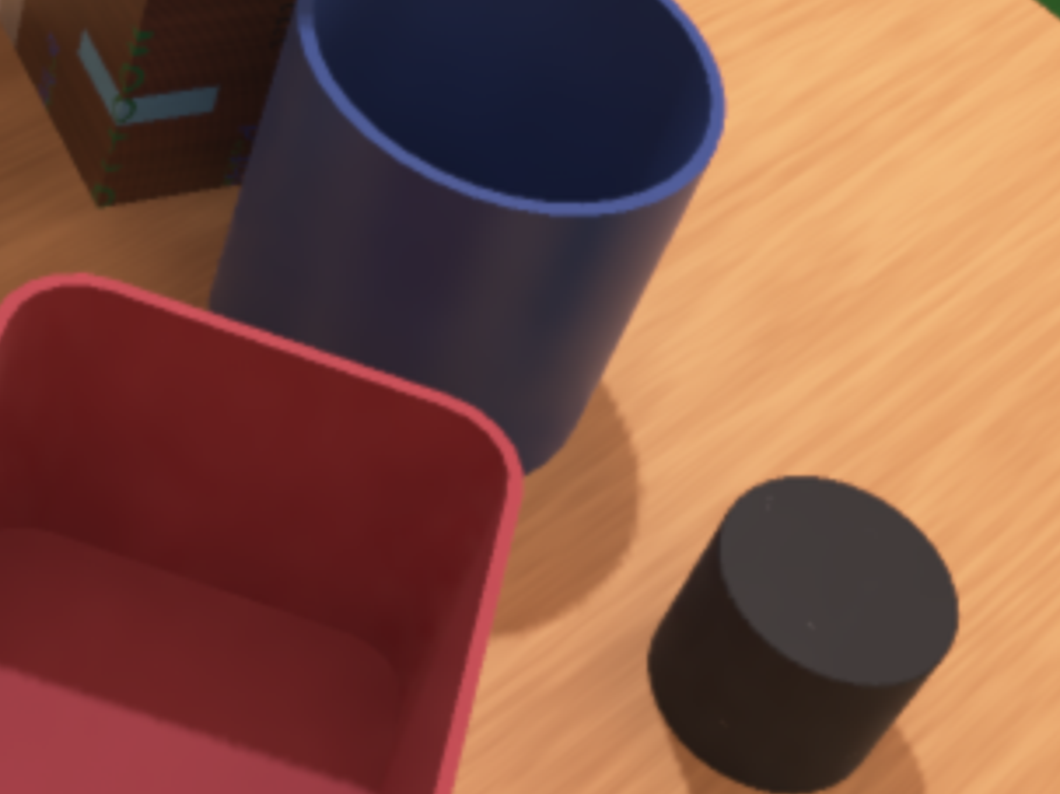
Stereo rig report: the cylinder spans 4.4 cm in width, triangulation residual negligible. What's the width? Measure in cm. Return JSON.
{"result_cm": 4.4}
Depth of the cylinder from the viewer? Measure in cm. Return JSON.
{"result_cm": 41.3}
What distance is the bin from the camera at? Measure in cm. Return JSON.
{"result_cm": 40.3}
